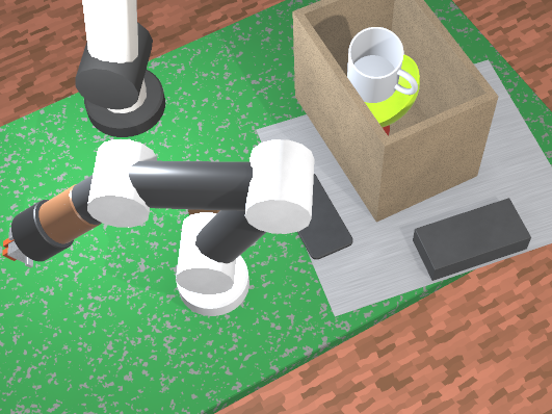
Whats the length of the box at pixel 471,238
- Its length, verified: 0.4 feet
0.4 feet
